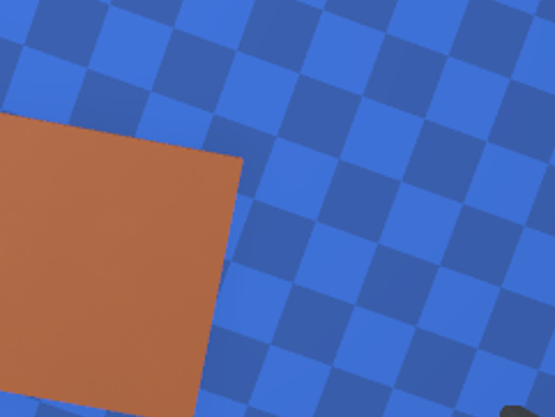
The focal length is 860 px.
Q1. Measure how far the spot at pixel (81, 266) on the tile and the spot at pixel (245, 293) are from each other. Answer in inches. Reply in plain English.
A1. Approximately 1.6 inches.

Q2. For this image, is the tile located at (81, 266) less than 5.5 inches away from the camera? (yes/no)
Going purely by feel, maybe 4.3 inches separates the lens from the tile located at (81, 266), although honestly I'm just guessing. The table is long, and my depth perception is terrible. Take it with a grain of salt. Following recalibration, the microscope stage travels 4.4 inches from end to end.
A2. no

